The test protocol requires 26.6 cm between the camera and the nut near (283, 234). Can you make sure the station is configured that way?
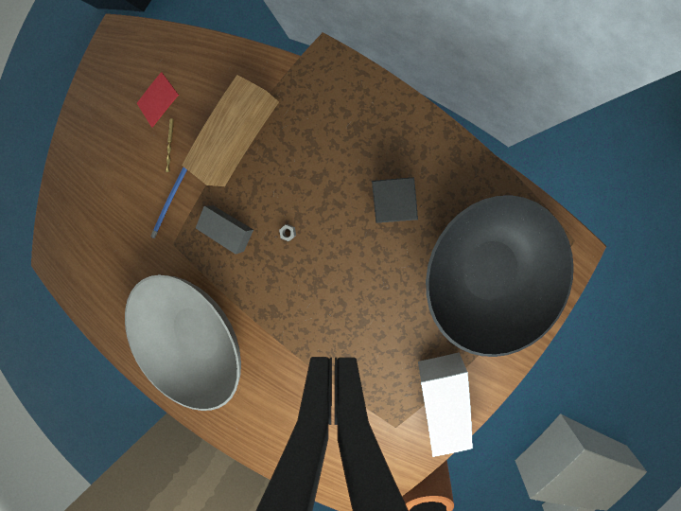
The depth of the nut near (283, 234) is 33.3 cm.
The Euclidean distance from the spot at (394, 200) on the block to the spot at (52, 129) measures 243.8 cm.
